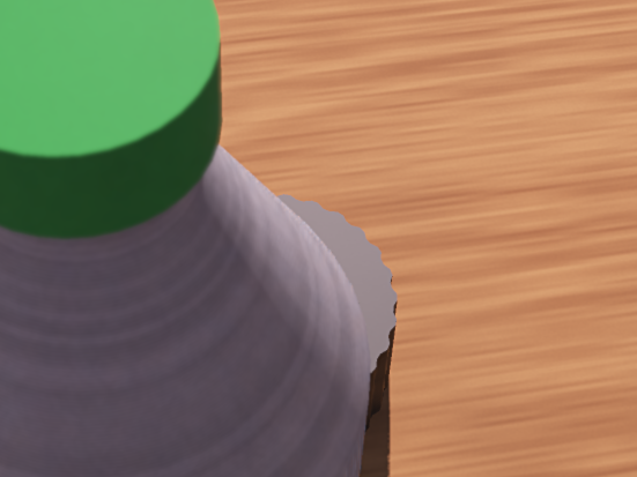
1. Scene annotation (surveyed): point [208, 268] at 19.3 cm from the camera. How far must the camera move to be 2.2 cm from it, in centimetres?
17.1 cm
